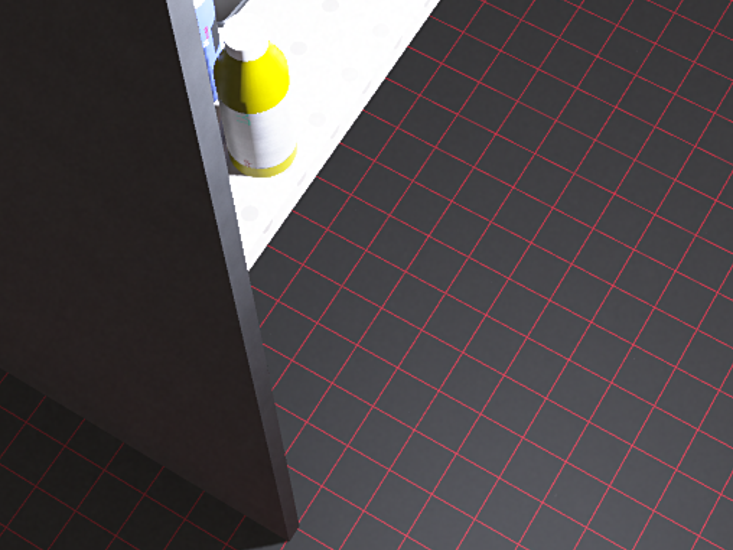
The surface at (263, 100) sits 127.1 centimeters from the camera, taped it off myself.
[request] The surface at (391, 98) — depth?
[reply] Relative to the camera, the surface at (391, 98) sits at a depth of 224.9 centimeters.
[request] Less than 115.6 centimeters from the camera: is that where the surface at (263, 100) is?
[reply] No.
